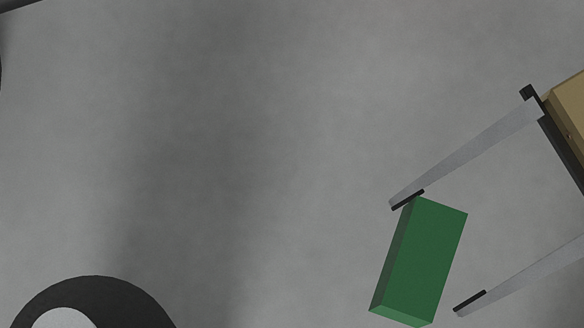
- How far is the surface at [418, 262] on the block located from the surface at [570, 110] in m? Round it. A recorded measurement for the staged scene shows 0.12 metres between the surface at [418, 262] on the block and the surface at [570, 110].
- 0.12 metres
